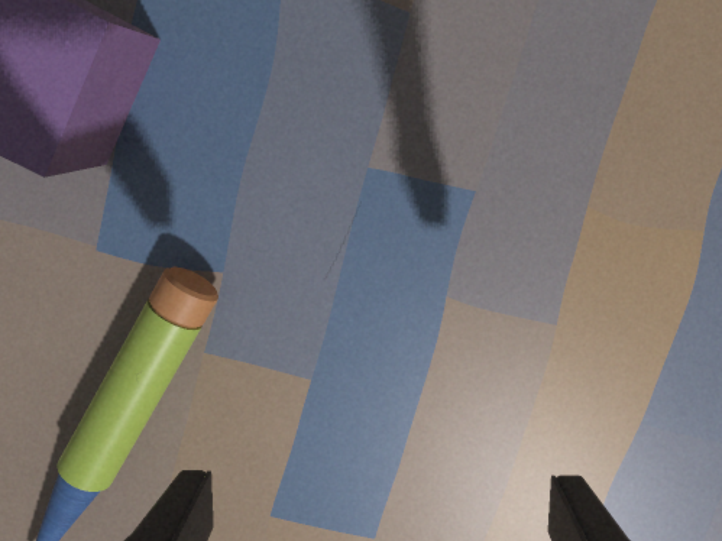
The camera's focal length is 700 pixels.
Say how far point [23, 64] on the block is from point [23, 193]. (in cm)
5.1

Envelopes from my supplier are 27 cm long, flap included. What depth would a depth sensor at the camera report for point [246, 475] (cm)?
20.3

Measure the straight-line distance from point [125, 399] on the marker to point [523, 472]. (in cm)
11.2

